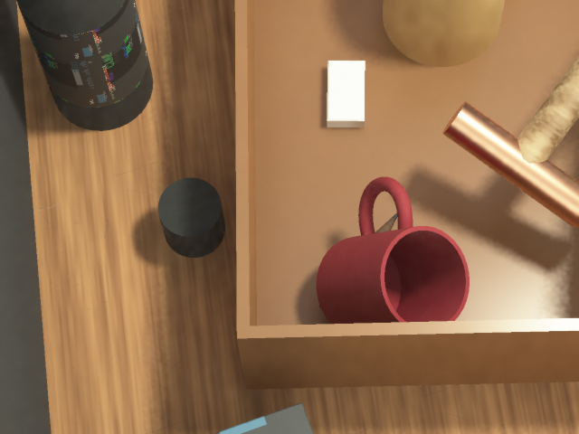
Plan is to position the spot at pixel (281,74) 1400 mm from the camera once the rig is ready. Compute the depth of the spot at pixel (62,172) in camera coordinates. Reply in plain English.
1148 mm.

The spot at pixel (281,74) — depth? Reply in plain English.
It's roughly 1170 mm from the lens.

